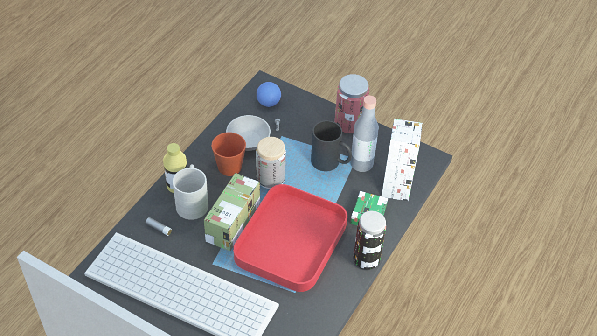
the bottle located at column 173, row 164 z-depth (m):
2.1
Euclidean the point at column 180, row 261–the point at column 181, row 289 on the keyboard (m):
0.08
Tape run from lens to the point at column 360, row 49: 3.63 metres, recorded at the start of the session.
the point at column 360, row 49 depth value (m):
3.63
